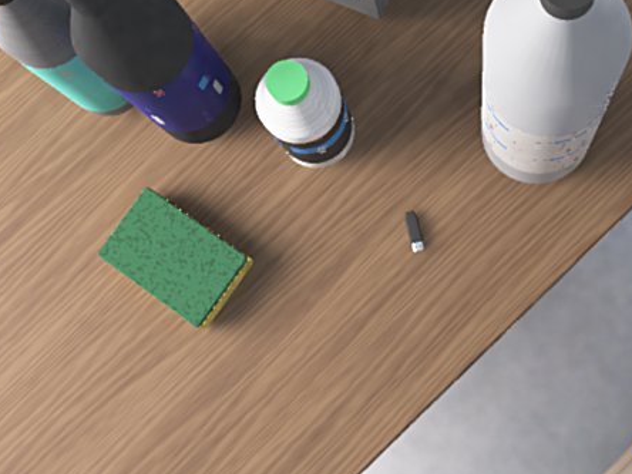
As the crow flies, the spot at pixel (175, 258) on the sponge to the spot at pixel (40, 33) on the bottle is 21 centimetres.
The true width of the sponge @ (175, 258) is 6.9 centimetres.
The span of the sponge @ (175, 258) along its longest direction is 10.9 centimetres.
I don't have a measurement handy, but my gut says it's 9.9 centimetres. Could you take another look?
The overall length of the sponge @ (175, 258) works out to 10.9 centimetres.
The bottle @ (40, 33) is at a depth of 70.4 centimetres.
